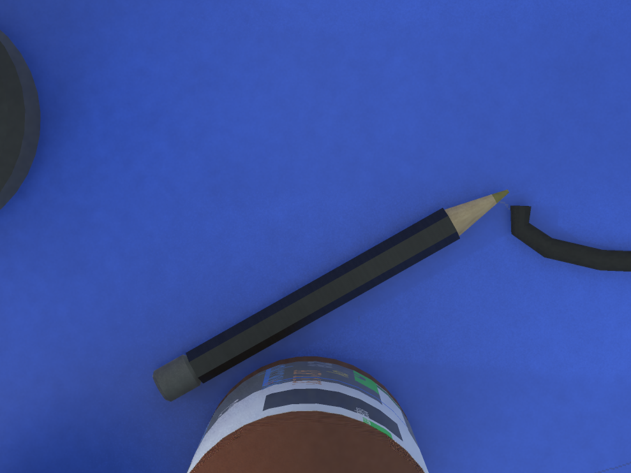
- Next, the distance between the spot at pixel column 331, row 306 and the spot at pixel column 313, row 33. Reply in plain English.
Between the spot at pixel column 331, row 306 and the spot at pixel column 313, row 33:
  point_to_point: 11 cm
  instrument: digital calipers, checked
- Going straight from the spot at pixel column 331, row 306 to the spot at pixel column 313, row 33 covers 11 cm.
